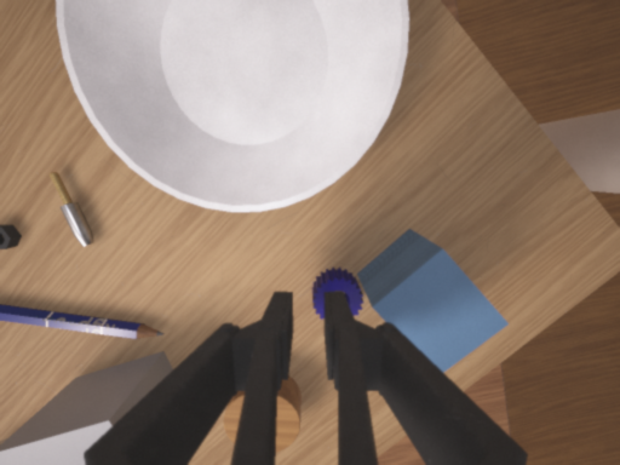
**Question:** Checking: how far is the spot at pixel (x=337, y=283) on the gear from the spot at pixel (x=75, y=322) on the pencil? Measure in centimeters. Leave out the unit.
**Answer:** 15.6

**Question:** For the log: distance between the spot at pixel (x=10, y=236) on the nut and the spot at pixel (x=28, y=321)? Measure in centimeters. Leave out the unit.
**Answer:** 5.1

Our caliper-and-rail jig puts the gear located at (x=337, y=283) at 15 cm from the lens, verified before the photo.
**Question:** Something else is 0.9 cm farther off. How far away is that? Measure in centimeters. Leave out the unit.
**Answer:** 15.9

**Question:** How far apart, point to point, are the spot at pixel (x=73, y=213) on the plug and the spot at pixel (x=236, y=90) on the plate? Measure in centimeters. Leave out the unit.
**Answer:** 11

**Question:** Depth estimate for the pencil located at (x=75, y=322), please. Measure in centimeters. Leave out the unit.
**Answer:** 16.4

